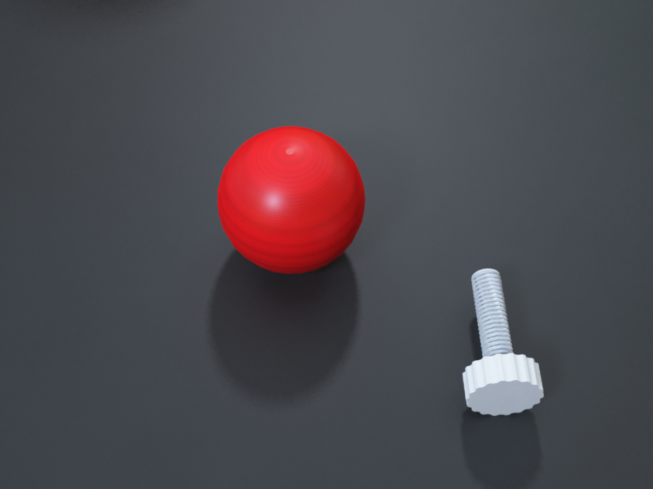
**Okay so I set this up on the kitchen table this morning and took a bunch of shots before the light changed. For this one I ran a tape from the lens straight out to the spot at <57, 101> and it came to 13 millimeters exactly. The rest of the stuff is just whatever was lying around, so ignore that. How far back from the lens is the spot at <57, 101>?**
That 13 millimeters doesn't fit this picture. I'd estimate 317 millimeters.

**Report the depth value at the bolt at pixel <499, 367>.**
About 240 millimeters.

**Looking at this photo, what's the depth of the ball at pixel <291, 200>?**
About 249 millimeters.

